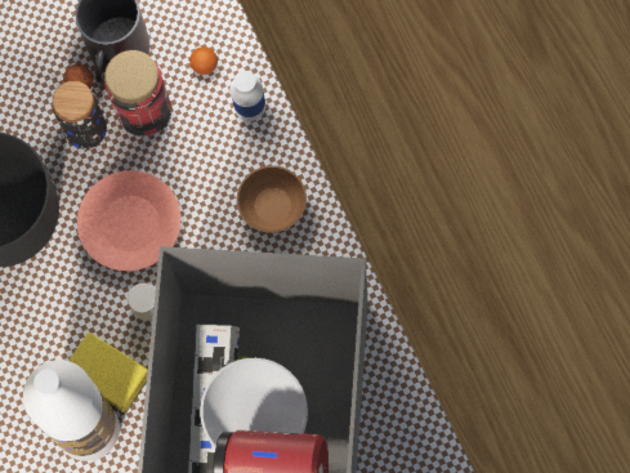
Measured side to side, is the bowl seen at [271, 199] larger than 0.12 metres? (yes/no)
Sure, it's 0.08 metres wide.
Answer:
no
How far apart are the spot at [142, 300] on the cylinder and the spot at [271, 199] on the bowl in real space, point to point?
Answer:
about 0.2 metres
